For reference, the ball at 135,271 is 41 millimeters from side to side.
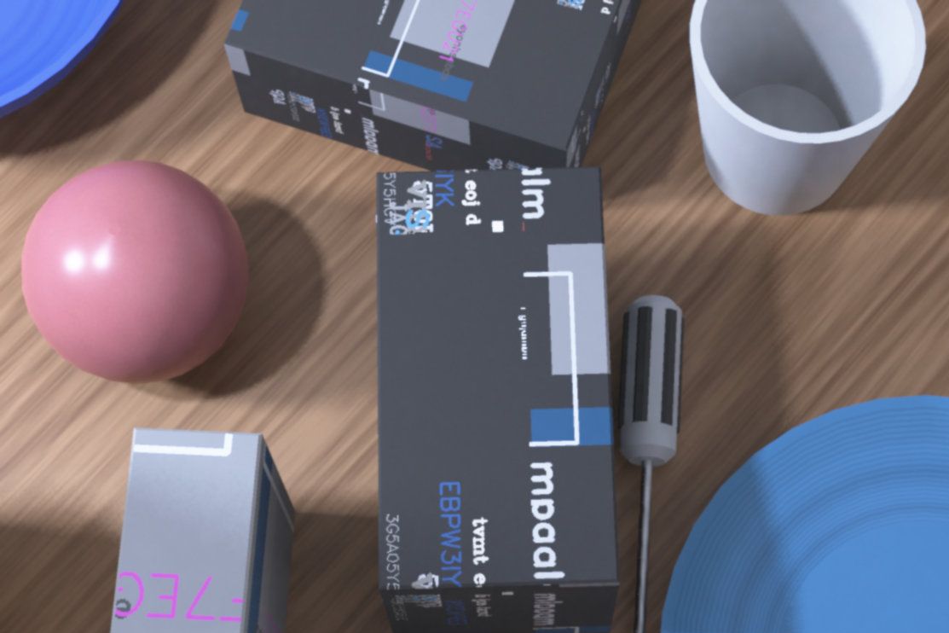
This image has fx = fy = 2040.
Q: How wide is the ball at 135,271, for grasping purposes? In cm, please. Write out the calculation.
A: Actual span = 4.1 cm (as stated)
No estimate is needed, so the answer is 4.1 cm.
